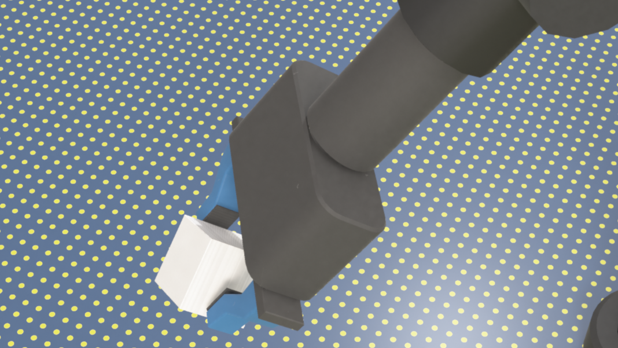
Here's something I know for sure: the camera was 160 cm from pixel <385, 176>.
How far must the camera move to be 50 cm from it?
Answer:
110 cm
